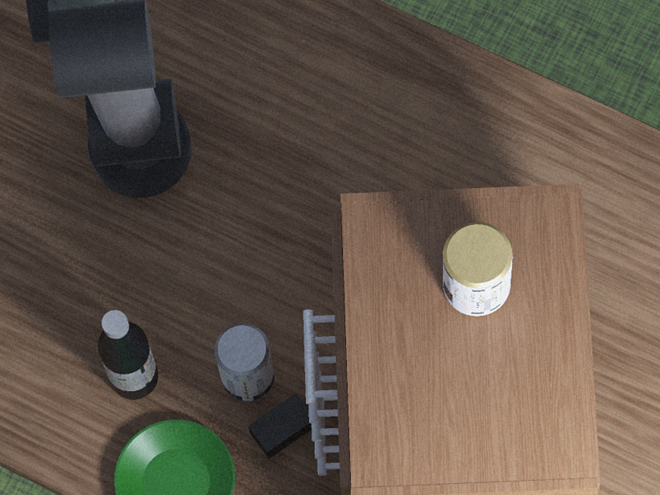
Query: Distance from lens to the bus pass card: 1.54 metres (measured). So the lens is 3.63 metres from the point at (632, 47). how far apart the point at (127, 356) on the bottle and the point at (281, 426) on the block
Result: 0.18 metres
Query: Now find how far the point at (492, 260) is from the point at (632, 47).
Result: 1.15 metres
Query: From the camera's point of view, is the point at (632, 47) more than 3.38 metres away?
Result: yep
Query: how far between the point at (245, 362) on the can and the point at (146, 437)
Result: 0.14 metres
